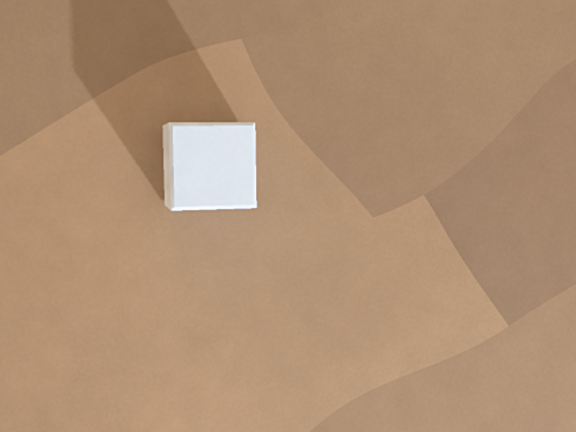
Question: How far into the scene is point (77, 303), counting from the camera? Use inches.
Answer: approx. 6.1 inches

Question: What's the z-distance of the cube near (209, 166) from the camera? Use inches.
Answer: approx. 5.6 inches

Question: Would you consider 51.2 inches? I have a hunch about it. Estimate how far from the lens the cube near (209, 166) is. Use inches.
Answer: approx. 5.6 inches

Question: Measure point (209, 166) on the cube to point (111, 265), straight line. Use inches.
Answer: approx. 1.3 inches

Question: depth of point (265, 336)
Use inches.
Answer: approx. 6.5 inches

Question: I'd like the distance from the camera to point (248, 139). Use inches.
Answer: approx. 5.7 inches

